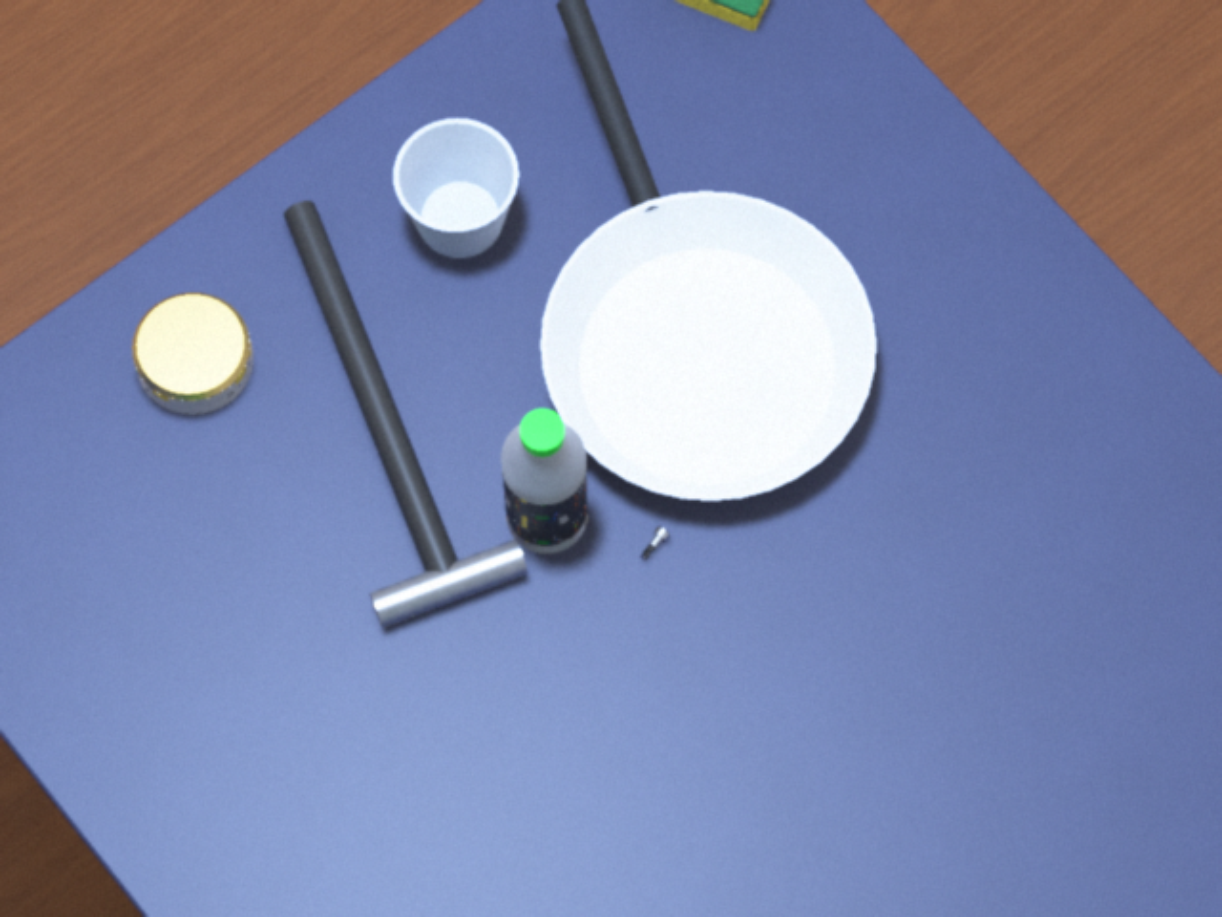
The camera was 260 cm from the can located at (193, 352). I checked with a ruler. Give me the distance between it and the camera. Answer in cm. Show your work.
Depth = 260.0 cm (from the question)
So the depth is 260.0 cm.
